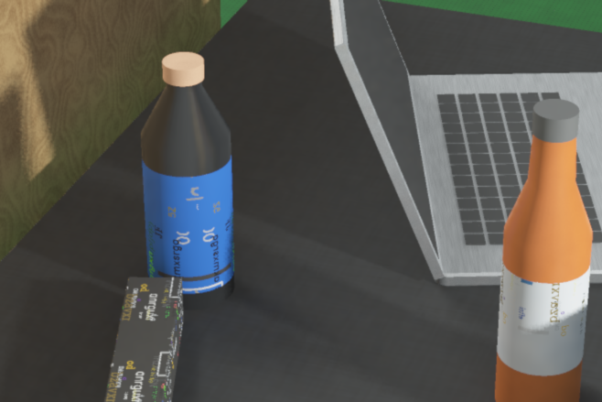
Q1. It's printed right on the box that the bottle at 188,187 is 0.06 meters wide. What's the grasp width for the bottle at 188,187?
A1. 0.06 meters

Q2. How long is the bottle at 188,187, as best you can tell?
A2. 0.19 meters

